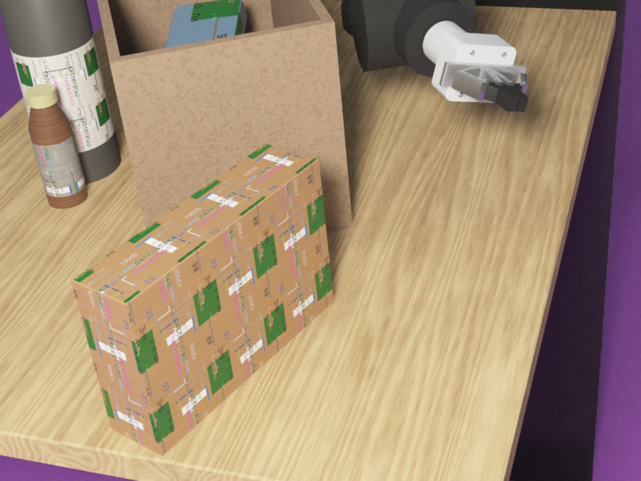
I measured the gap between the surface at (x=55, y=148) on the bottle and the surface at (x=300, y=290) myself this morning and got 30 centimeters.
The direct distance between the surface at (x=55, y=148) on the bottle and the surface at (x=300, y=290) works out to 30 centimeters.
